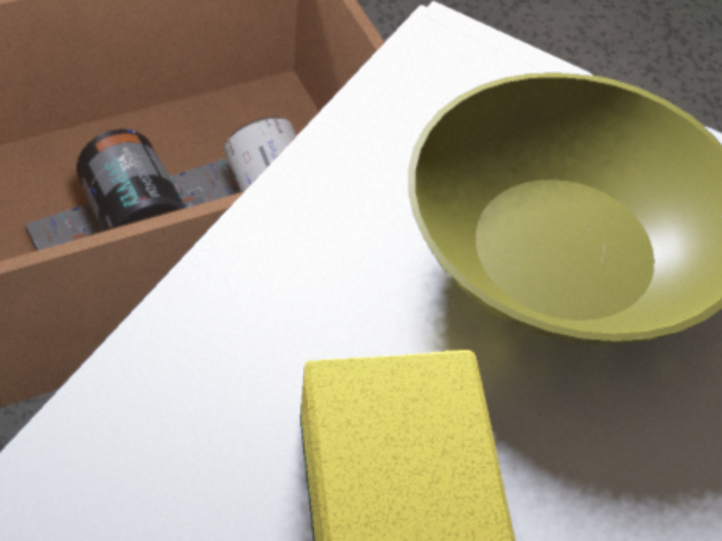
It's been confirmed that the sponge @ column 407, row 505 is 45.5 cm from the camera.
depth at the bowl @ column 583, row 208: 60.7 cm
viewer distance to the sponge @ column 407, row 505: 45.5 cm
